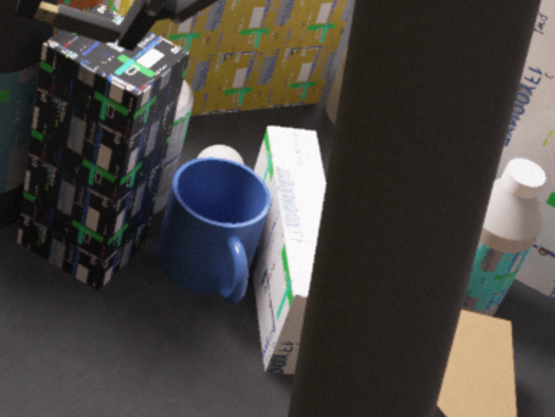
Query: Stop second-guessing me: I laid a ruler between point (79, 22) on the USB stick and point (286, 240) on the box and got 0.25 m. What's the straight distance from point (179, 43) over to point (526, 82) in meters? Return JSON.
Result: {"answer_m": 0.291}
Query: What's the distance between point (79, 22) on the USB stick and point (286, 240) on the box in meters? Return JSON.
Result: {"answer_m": 0.25}
